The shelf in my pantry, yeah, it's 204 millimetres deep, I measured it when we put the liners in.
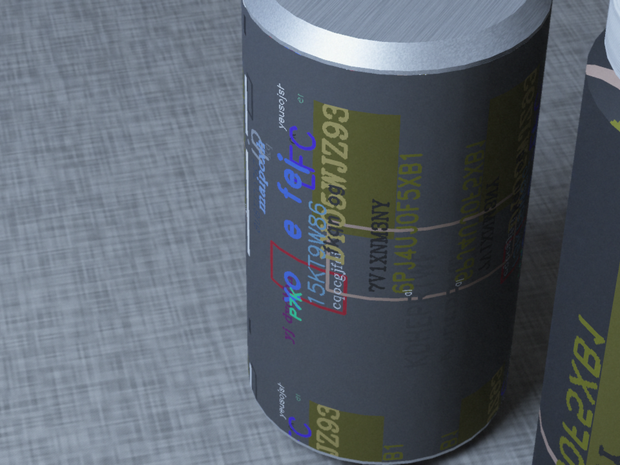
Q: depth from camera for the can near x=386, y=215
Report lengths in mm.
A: 359 millimetres
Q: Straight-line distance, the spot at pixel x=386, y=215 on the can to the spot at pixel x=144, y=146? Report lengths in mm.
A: 168 millimetres
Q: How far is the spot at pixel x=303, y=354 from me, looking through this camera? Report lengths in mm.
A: 393 millimetres
